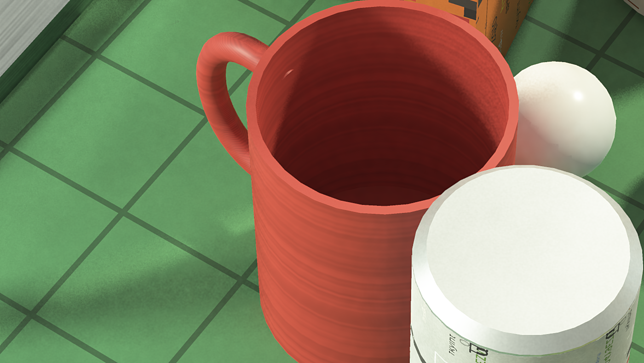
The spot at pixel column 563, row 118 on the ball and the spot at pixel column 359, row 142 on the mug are 0.07 m apart.
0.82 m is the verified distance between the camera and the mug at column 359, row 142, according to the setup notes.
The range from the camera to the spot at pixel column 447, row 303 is 0.67 m.
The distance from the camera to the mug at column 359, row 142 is 0.82 m.
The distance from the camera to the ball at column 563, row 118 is 0.81 m.
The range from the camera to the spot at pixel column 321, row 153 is 0.82 m.
